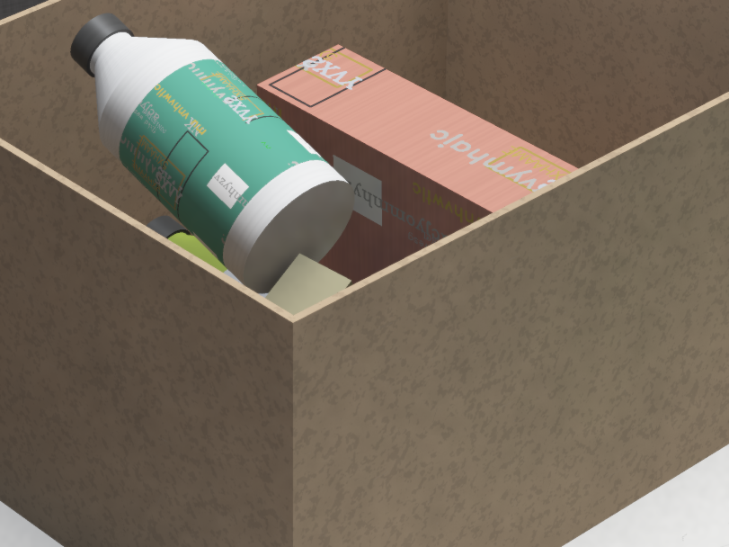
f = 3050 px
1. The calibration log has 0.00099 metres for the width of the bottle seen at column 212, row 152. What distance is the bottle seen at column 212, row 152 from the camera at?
~1.43 metres
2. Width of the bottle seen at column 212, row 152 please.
Roughly 0.07 metres. The 0.00099 metres figure must have the wrong number or unit.
